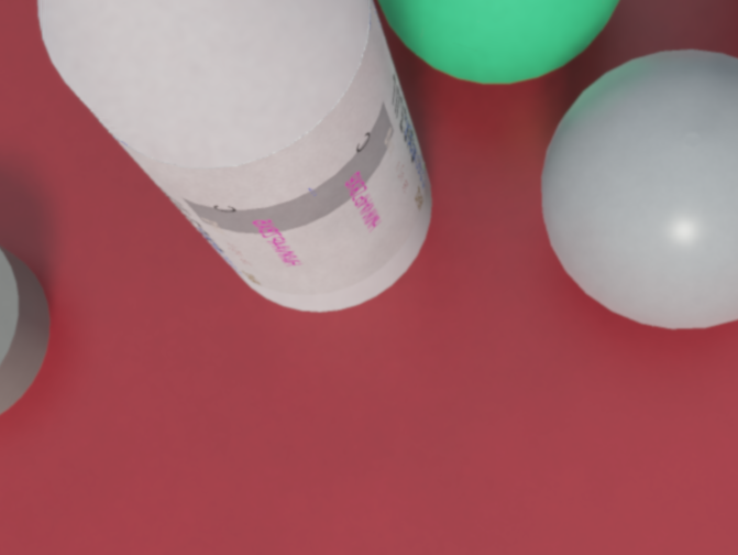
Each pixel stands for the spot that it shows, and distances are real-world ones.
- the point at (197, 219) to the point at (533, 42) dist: 8 centimeters
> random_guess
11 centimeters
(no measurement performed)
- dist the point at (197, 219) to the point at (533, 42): 8 centimeters
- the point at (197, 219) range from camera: 25 centimeters
